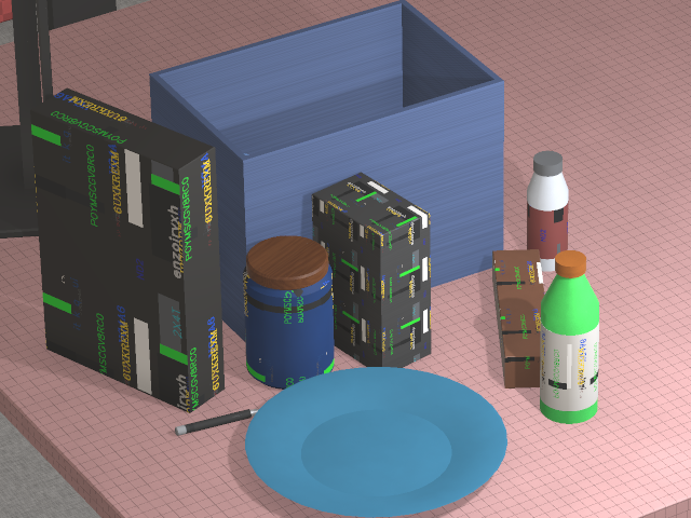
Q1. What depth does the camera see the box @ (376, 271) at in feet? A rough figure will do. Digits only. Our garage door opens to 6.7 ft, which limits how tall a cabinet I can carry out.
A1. 13

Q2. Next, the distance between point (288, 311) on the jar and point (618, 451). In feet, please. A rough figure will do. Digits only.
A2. 1

